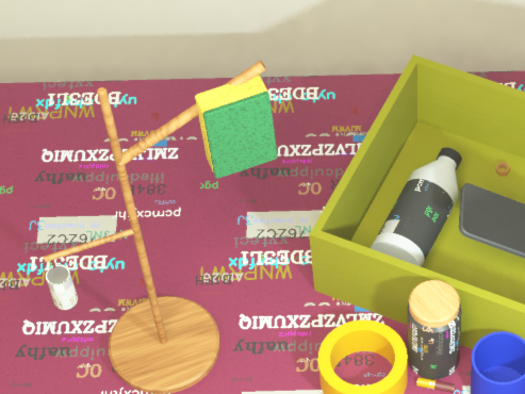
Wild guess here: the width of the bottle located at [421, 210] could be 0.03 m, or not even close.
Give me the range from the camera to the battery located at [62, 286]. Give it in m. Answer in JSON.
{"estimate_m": 1.86}

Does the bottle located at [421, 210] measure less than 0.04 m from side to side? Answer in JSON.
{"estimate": false}

